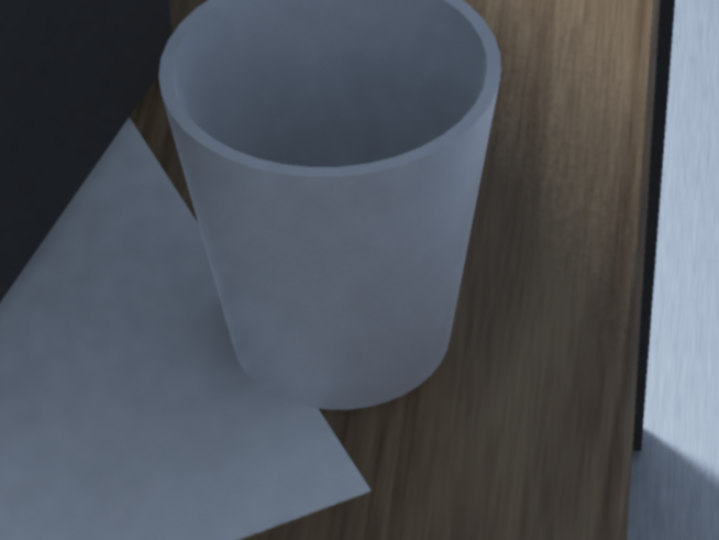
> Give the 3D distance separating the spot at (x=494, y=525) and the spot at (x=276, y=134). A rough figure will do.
11 centimetres
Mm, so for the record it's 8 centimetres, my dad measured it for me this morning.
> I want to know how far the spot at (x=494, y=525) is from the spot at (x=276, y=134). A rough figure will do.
8 centimetres
